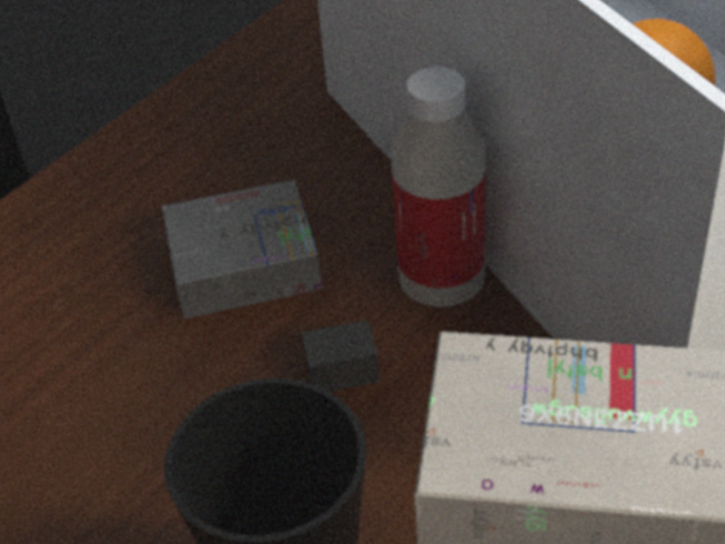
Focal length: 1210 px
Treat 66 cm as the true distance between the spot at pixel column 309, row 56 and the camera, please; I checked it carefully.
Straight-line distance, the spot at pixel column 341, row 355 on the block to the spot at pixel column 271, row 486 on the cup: 7 cm.
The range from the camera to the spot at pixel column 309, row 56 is 66 cm.
